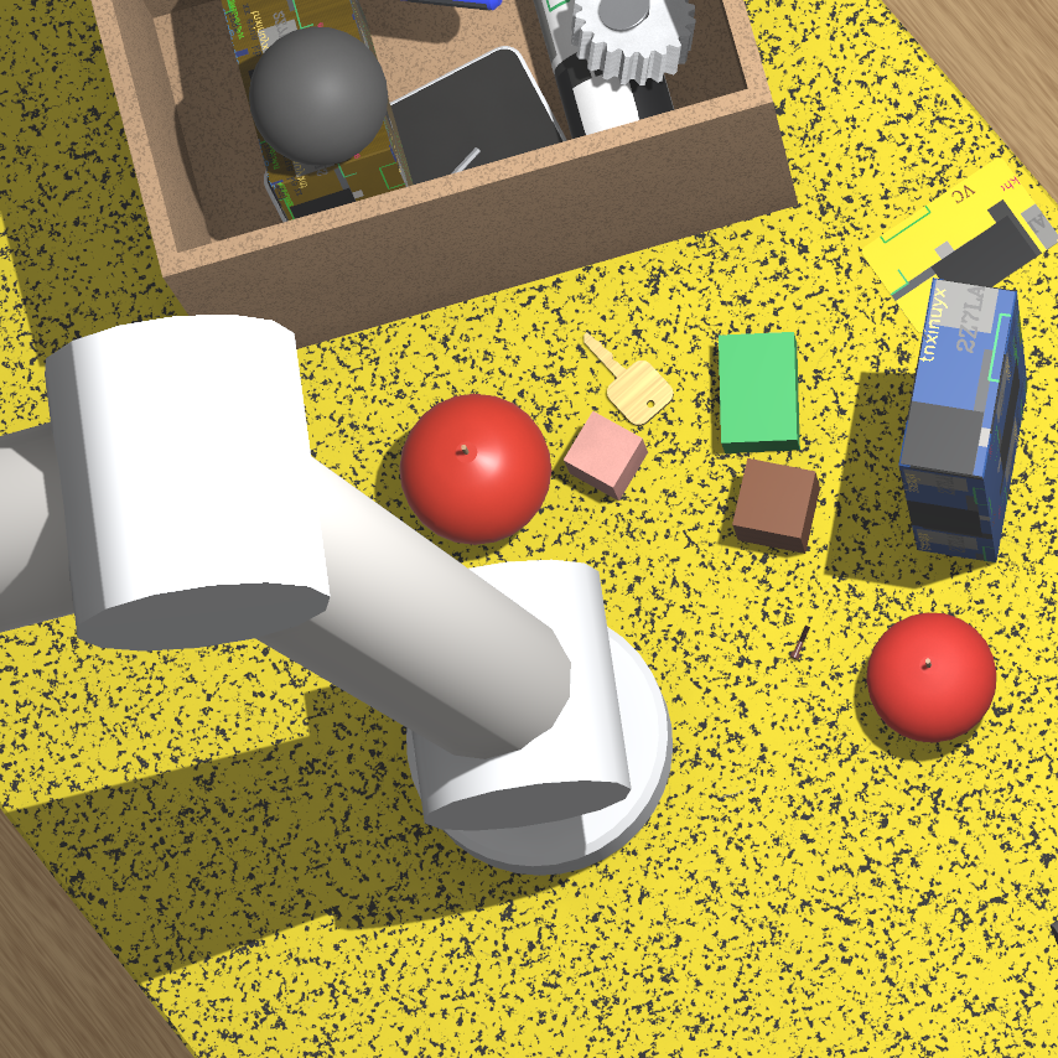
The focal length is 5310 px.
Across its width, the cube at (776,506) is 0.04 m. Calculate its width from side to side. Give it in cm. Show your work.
Actual span = 4.0 cm (as stated)
There's nothing to calculate: the width is 4.0 cm.
